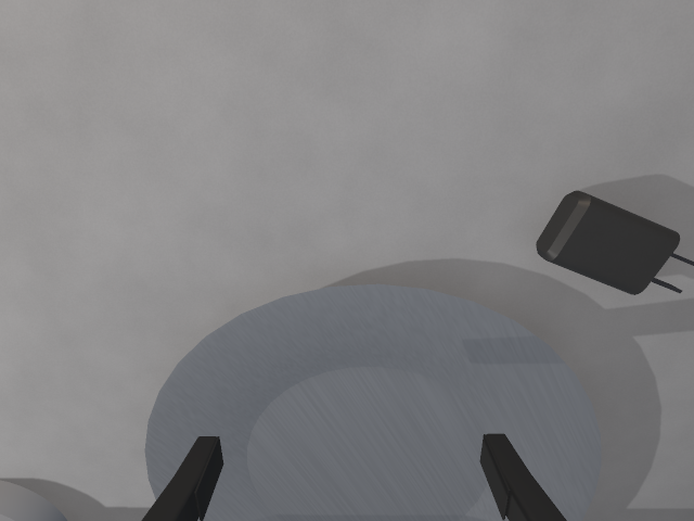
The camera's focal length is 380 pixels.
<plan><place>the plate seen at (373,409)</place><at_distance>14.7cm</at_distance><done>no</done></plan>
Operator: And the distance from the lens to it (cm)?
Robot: Approx. 20.5cm
